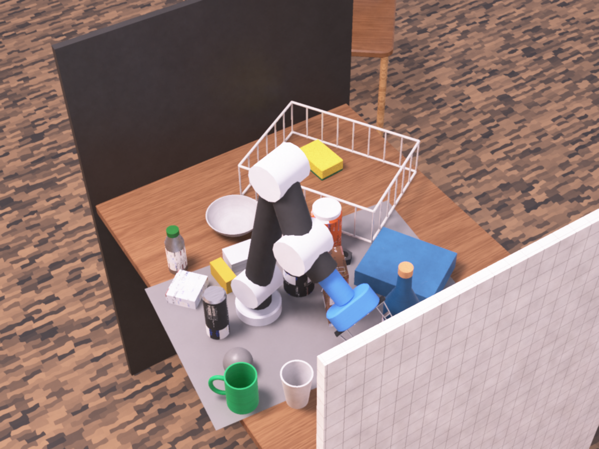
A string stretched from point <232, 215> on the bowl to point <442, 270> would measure 1.8 ft.
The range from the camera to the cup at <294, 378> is 6.4 ft.
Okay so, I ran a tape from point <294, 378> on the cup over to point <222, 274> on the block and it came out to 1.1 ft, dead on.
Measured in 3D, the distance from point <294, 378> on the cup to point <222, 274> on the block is 1.1 ft.
